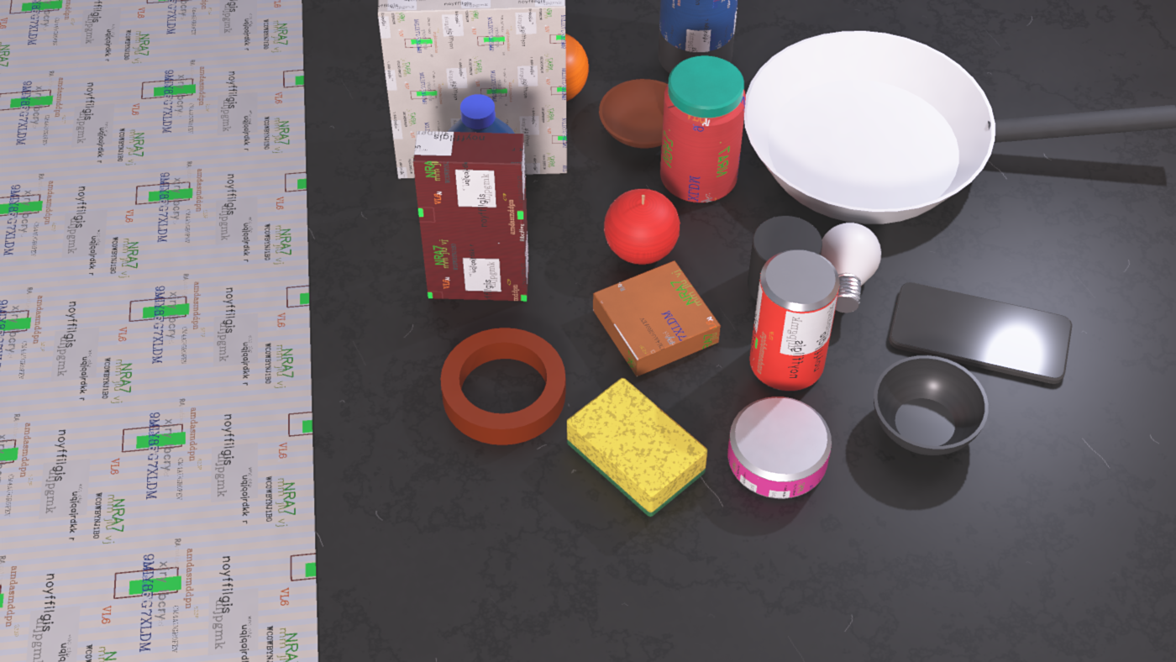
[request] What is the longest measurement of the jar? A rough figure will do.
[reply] 14 cm
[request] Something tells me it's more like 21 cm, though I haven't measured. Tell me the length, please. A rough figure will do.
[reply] 14 cm
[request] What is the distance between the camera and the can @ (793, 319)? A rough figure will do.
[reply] 143 cm
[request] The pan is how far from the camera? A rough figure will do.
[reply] 170 cm
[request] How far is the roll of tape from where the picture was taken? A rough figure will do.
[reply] 146 cm
